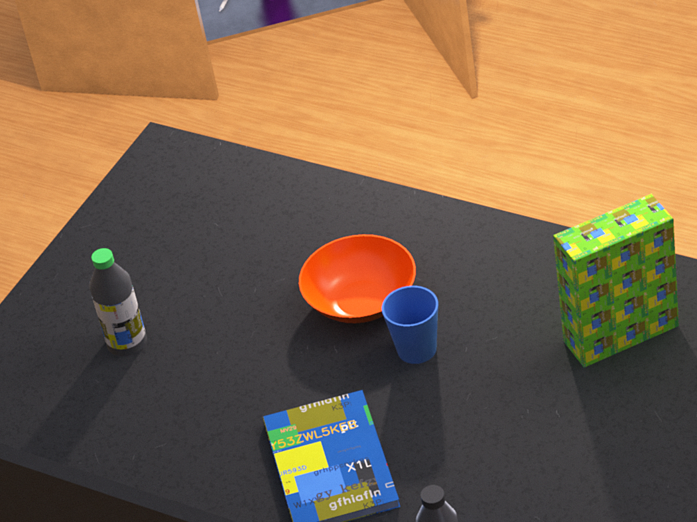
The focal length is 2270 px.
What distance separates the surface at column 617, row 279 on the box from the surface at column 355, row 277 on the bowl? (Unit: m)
roughly 0.45 m
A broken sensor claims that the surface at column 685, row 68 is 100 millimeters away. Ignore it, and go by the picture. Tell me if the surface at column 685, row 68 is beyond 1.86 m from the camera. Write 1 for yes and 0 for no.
1
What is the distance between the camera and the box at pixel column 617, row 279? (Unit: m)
roughly 3.13 m
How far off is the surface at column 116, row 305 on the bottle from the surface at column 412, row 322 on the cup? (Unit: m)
roughly 0.43 m
